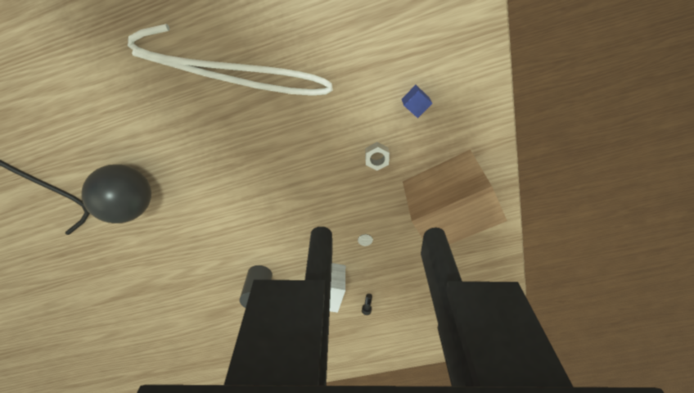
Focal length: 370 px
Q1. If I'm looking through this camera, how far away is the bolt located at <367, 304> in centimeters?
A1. The bolt located at <367, 304> sits 55 cm from the camera.

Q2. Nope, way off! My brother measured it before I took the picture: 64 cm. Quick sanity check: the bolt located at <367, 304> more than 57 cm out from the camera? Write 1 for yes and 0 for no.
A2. 1

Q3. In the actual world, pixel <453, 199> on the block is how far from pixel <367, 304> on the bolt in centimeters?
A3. The 3D distance between pixel <453, 199> on the block and pixel <367, 304> on the bolt comes to 29 cm.

